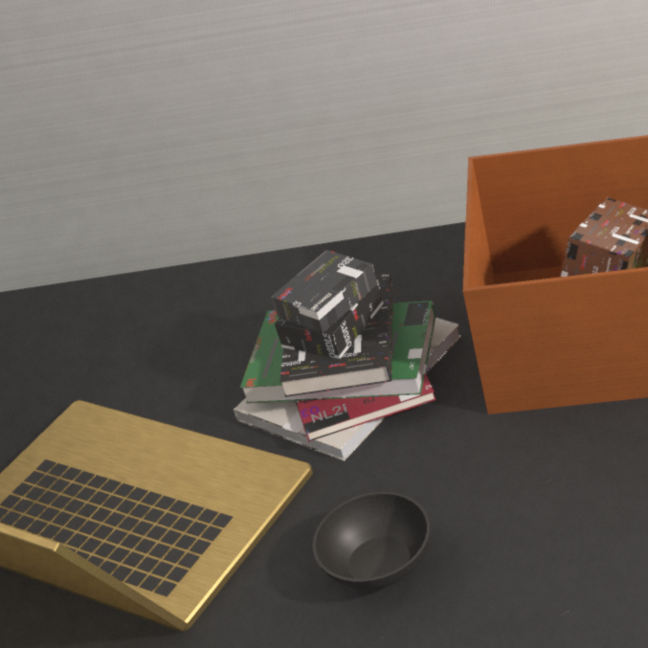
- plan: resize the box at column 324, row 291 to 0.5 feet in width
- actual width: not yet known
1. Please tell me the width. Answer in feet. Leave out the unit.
0.3
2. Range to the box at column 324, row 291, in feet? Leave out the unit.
4.5
